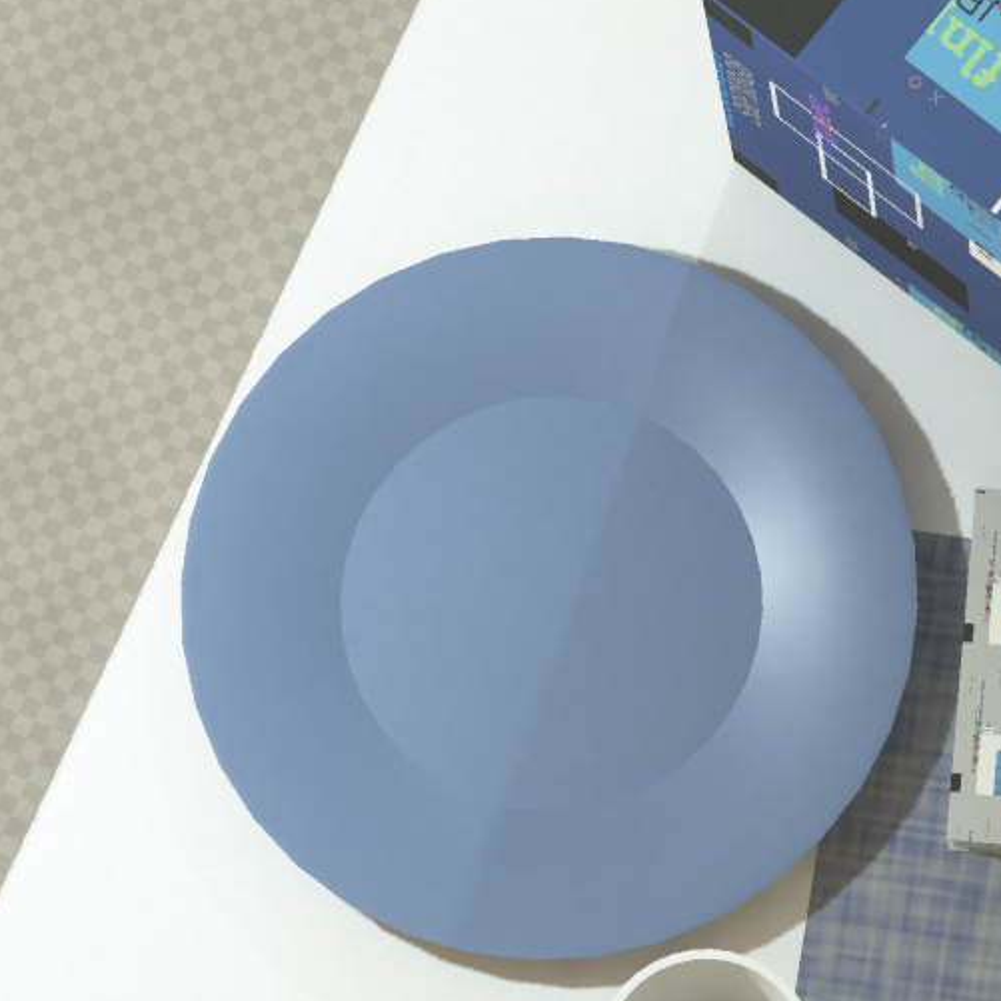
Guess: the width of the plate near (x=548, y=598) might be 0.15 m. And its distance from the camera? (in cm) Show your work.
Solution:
True size ≈ 24.0 cm
Edges: (224, 436), (874, 761)
Size in pixels = √((874 - 224)² + (761 - 436)²) = 727 px
Focal length ≈ 8790 px
Depth = focal length · true size / size in pixels = 8790 · 24.0 / 727 = 290.2 cm
